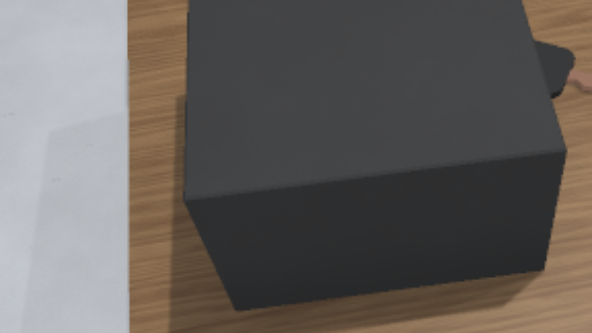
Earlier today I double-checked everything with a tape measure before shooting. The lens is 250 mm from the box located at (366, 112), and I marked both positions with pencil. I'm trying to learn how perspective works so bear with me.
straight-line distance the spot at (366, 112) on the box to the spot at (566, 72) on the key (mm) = 127
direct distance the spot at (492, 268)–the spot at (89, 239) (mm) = 155
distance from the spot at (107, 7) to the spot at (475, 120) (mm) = 227
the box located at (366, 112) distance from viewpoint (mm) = 250
